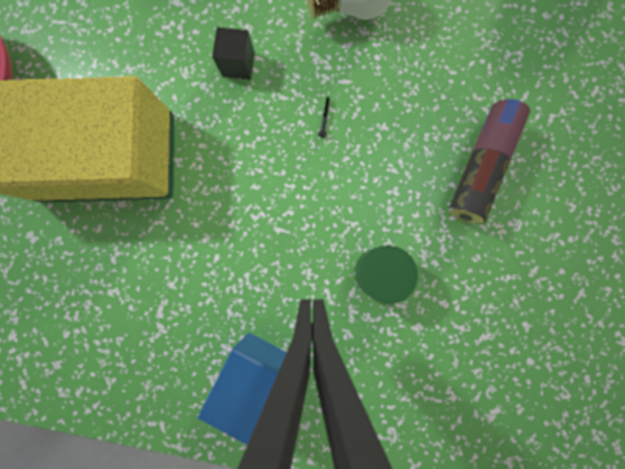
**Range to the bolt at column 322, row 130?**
Looks like 18.4 centimetres.

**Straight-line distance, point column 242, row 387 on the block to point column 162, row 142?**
The distance is about 14.1 centimetres.

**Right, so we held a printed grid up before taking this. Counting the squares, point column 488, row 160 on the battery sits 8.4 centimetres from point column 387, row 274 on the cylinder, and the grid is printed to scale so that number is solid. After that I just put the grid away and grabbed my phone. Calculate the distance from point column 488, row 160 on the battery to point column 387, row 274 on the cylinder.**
From what you told me, 8.4 centimetres.

